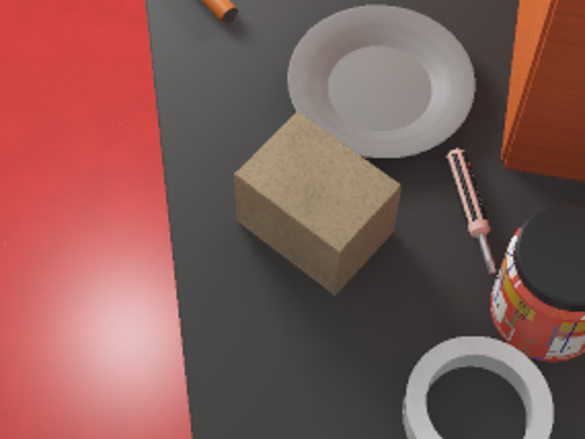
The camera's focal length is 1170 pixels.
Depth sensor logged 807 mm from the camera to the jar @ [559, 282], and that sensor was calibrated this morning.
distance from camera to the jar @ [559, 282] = 807 mm
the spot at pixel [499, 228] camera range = 942 mm
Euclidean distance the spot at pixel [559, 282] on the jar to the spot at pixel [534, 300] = 23 mm
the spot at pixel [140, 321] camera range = 1569 mm
